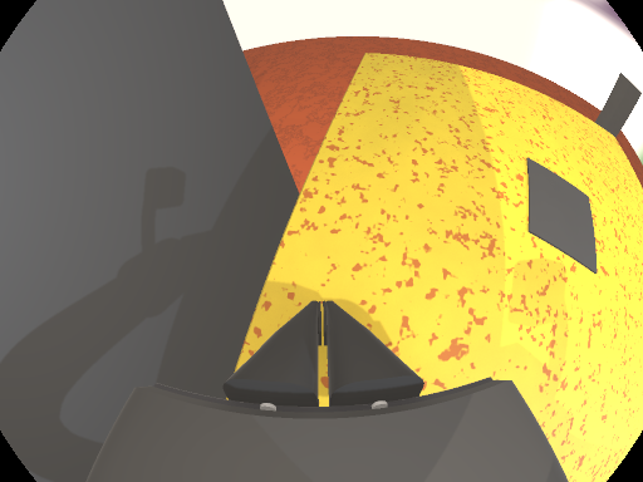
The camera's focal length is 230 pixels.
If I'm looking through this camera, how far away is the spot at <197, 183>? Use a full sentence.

The camera sees the spot at <197, 183> at a depth of 348mm.

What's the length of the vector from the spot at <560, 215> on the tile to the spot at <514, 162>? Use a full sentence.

The 3D distance between the spot at <560, 215> on the tile and the spot at <514, 162> comes to 65mm.

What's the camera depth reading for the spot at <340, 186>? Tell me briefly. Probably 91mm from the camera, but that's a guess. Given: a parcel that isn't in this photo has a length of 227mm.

The depth at the spot at <340, 186> is 169mm.

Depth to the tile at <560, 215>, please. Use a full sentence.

The range from the camera to the tile at <560, 215> is 122mm.

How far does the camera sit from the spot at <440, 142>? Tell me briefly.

The spot at <440, 142> sits 175mm from the camera.

